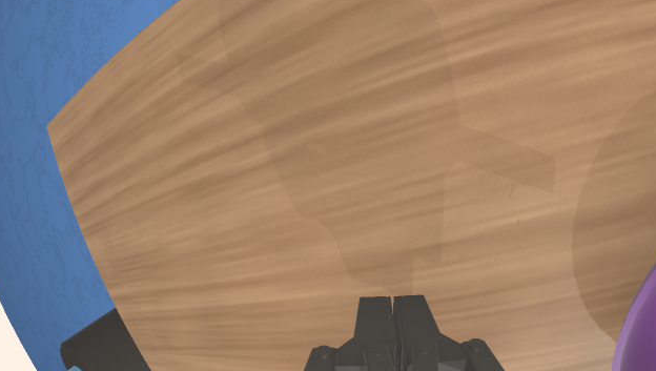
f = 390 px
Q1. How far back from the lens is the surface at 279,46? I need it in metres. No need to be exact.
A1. Somewhere near 0.14 m.

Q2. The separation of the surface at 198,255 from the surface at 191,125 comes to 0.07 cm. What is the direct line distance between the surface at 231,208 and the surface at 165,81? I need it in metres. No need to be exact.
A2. 0.07 m or so.

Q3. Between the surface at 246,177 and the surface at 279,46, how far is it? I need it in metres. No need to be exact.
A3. I get 0.06 m.

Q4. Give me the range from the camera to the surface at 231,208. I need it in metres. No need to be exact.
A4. Somewhere near 0.17 m.

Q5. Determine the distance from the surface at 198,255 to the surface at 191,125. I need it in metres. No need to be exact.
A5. That 0.07 cm doesn't fit this picture. I'd estimate 0.07 m.

